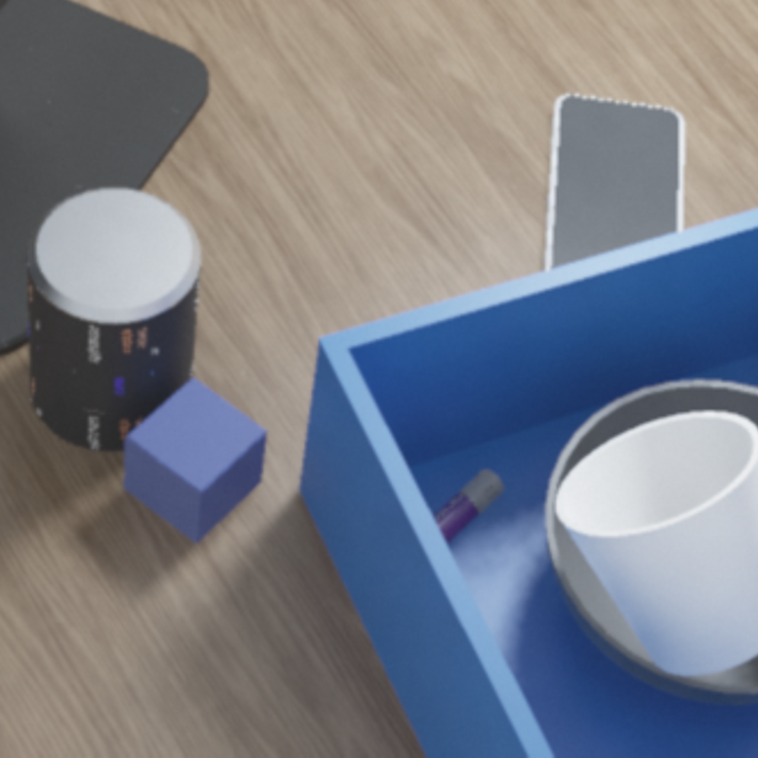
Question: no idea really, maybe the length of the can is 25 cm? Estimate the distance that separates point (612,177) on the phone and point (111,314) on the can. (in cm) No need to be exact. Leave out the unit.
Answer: 32

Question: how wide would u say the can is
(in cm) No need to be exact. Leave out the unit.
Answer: 7

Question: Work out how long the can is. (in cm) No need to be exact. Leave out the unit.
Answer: 13

